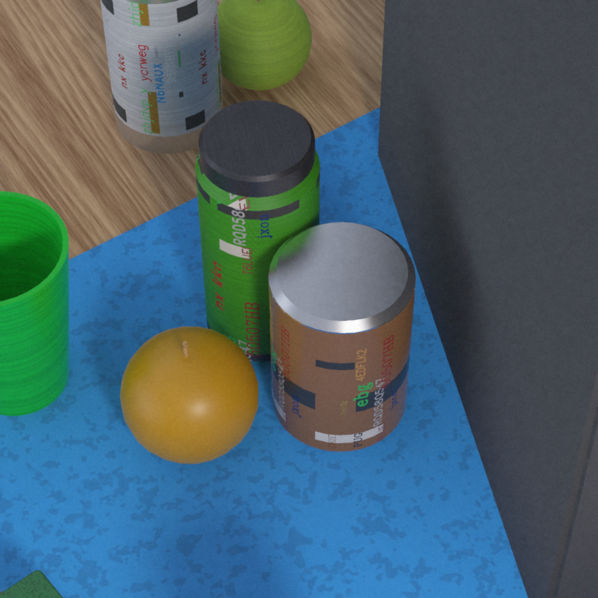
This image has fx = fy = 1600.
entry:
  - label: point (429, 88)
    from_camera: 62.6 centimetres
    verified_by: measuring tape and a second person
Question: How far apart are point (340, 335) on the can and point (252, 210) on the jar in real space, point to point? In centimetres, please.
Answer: About 5.9 centimetres.

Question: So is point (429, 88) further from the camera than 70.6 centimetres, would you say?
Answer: Nope.

